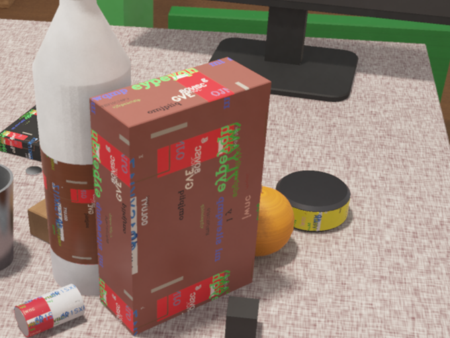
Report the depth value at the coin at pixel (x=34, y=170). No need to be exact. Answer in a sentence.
I'd say 104 cm.
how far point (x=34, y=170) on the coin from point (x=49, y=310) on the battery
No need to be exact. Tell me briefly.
About 30 cm, straight-line.
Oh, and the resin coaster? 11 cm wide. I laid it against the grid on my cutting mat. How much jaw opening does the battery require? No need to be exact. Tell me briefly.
Close to 3 cm.
